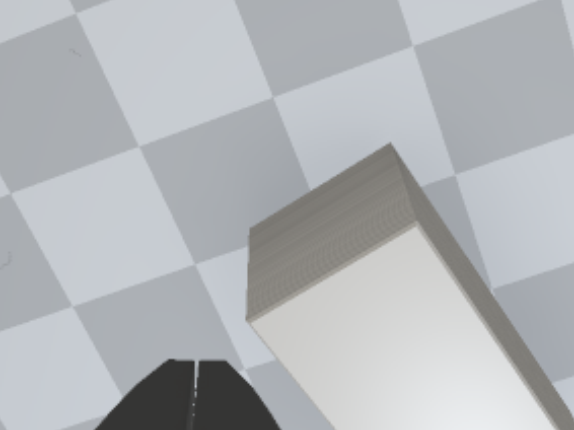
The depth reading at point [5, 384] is 29.7 cm.
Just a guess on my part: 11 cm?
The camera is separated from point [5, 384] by 29.7 cm.
